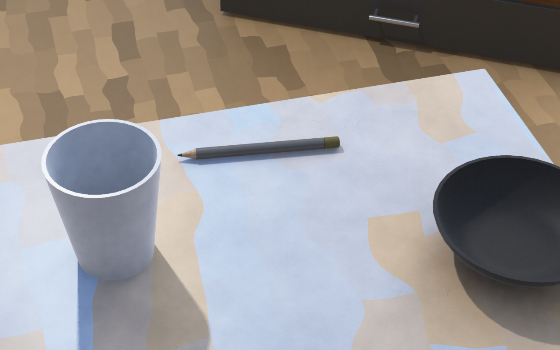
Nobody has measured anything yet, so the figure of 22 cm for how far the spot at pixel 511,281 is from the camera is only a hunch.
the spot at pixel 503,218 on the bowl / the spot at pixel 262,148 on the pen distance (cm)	21
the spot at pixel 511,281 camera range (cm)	68
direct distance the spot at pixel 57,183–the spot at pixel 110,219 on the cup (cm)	5.9
